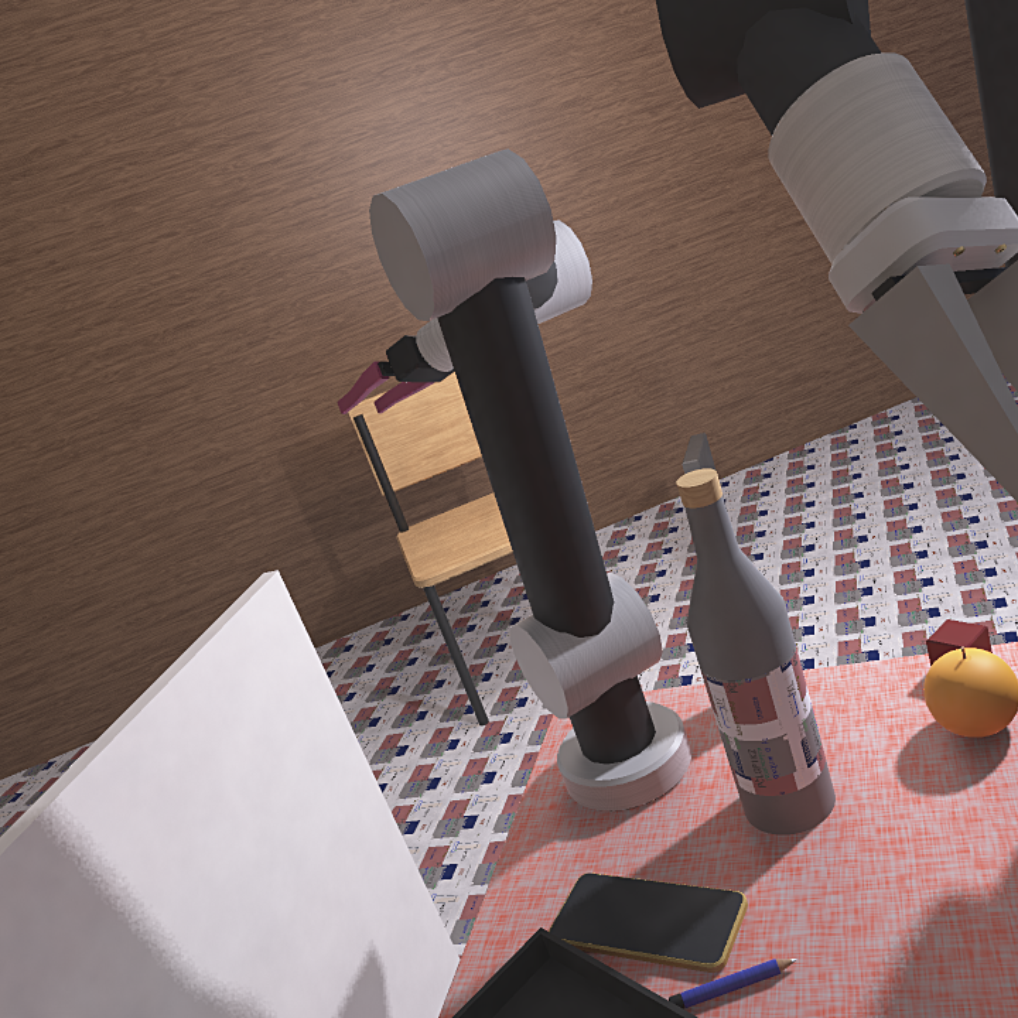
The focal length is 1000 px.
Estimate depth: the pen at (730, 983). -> 678 mm
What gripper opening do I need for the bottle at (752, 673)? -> 73 mm
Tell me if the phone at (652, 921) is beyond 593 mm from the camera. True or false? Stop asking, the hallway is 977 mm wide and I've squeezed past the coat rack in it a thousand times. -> true
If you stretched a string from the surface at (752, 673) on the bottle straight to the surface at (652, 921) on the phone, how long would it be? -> 201 mm
